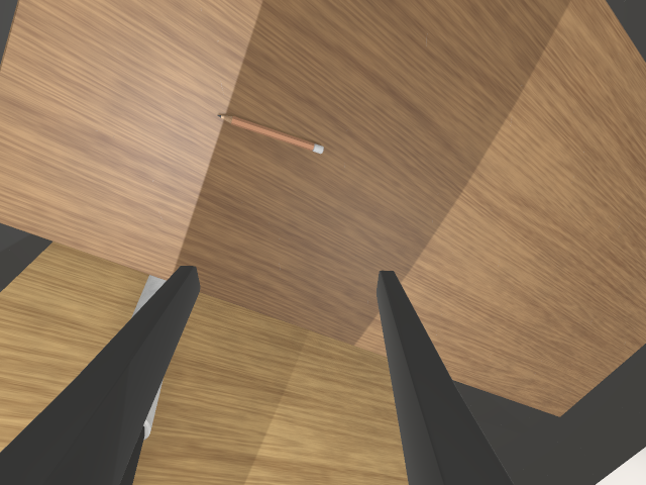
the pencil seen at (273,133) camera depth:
14 inches
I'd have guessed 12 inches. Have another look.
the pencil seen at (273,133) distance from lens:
14 inches
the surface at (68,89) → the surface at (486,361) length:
30 inches
